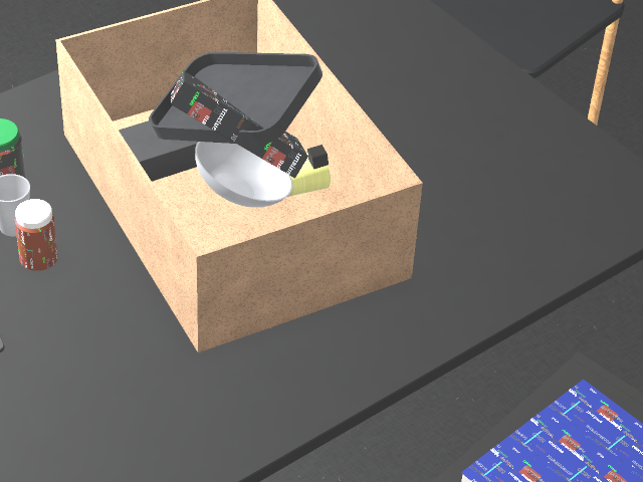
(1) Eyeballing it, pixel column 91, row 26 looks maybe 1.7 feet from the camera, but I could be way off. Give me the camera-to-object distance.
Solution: approximately 15.3 feet
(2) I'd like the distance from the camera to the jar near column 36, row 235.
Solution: approximately 8.8 feet
